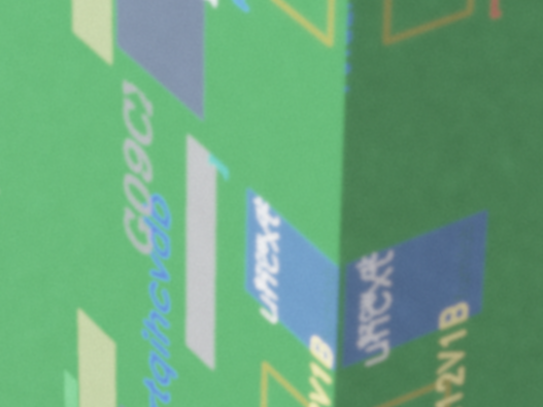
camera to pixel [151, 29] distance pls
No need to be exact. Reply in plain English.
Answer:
The camera sees pixel [151, 29] at a depth of 28 cm.
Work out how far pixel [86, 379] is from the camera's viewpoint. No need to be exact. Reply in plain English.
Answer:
The depth of pixel [86, 379] is 31 cm.
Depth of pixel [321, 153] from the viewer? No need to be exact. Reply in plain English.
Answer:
Measured from the camera, pixel [321, 153] is 26 cm away.
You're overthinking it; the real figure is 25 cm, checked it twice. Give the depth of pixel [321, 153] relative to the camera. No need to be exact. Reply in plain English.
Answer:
The z-distance from the camera to pixel [321, 153] is 25 cm.
